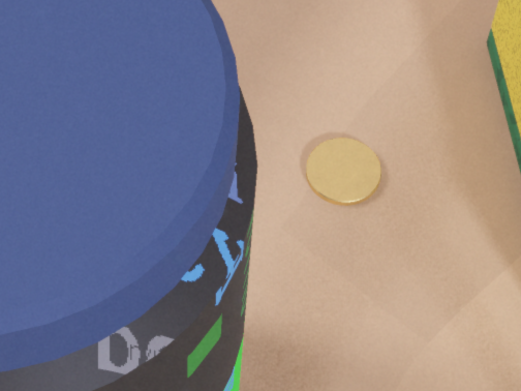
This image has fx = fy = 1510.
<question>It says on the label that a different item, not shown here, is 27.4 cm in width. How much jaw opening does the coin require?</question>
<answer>1.8 cm.</answer>
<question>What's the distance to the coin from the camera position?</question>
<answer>36.4 cm.</answer>
